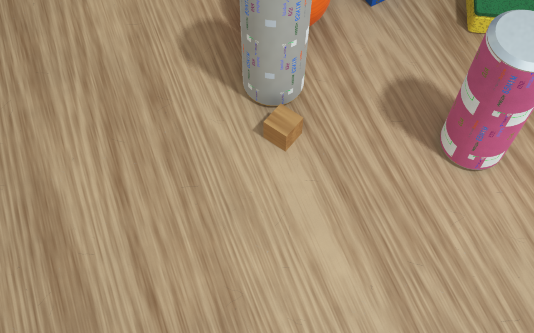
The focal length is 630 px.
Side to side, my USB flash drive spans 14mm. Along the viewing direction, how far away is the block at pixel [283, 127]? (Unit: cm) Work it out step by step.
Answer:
Physical size ≈ 3.0 cm
Edges: (268, 117), (298, 137)
Size in pixels = √((298 − 268)² + (137 − 117)²) = 36 px
Depth = focal length × physical size / size in pixels = 630 × 3.0 / 36 = 52.5 cm
